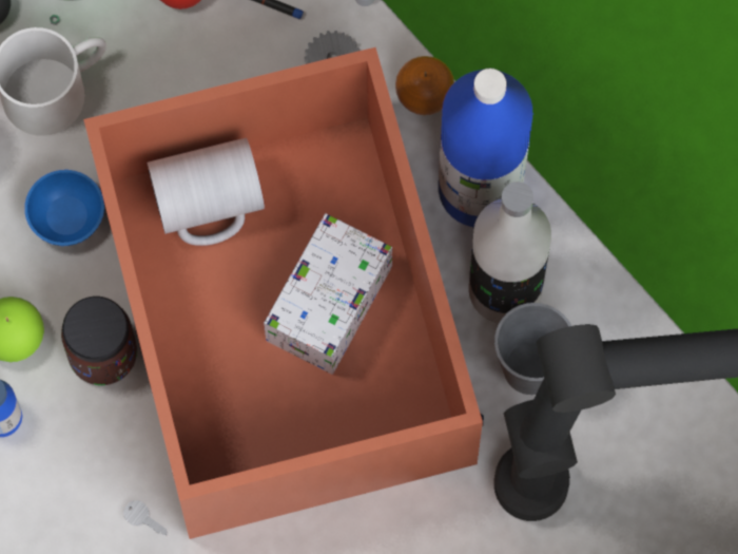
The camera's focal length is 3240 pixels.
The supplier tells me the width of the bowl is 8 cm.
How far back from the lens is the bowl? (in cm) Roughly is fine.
about 331 cm

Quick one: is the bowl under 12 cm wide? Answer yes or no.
yes

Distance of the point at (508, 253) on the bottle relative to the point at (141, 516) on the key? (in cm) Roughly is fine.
about 46 cm

